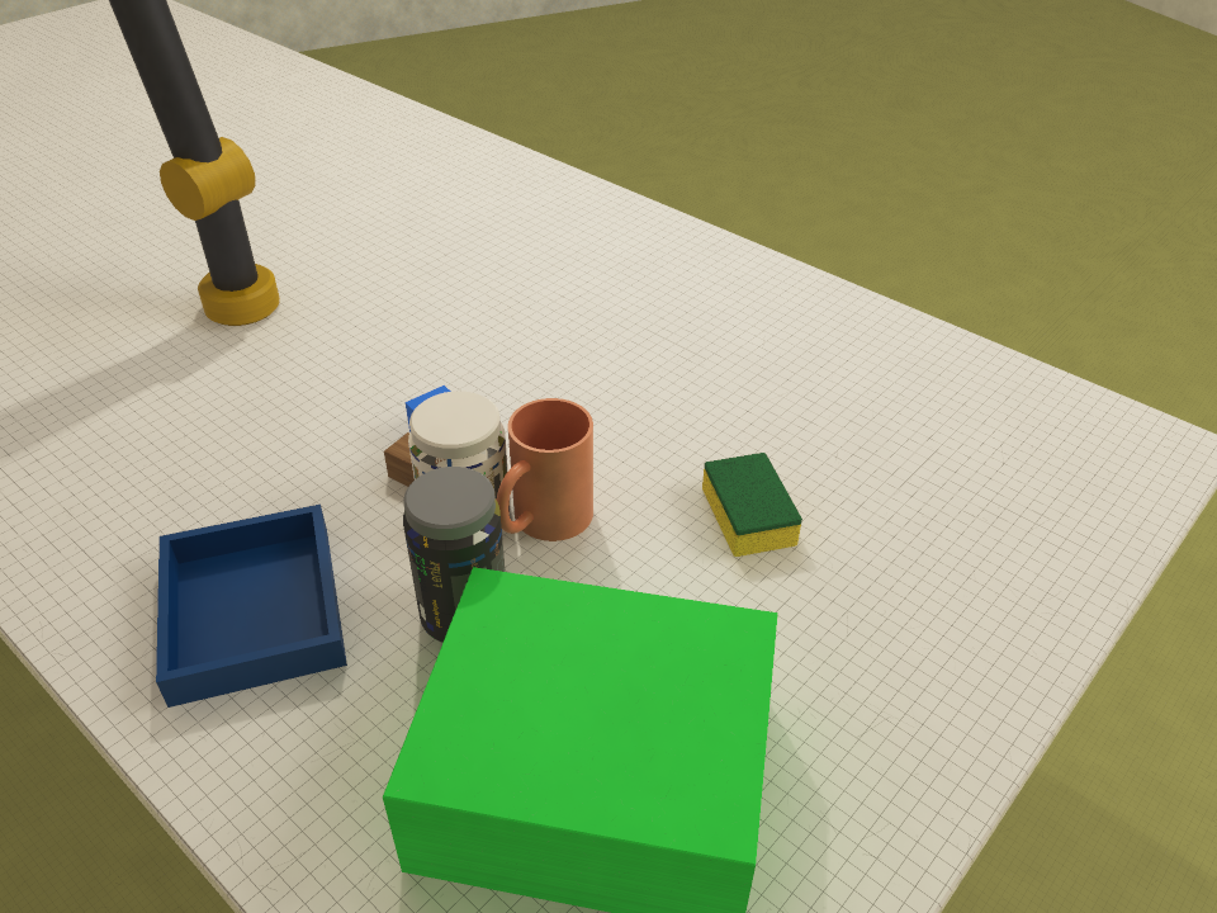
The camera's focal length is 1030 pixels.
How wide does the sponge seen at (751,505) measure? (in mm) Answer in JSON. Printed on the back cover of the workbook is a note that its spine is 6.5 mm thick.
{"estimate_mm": 62}

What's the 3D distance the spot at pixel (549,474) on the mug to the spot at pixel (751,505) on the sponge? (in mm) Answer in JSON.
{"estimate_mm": 170}

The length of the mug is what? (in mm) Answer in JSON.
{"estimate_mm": 117}

